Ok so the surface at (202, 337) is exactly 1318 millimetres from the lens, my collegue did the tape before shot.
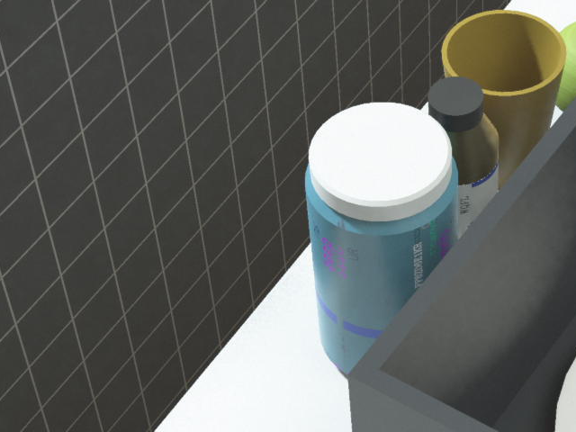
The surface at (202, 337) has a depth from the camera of 1318 millimetres.
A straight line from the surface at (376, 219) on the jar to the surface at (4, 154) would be 393 millimetres long.
